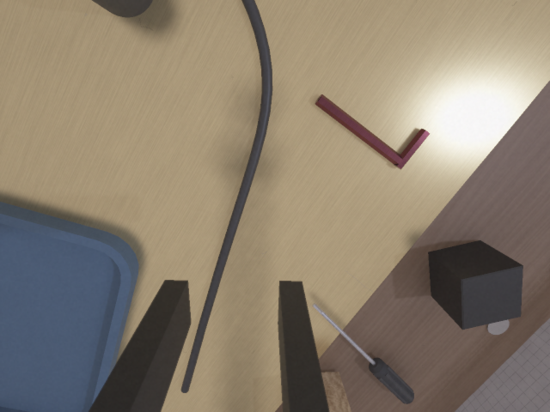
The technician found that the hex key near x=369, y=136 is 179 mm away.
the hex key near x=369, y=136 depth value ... 179 mm
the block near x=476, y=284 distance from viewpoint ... 181 mm
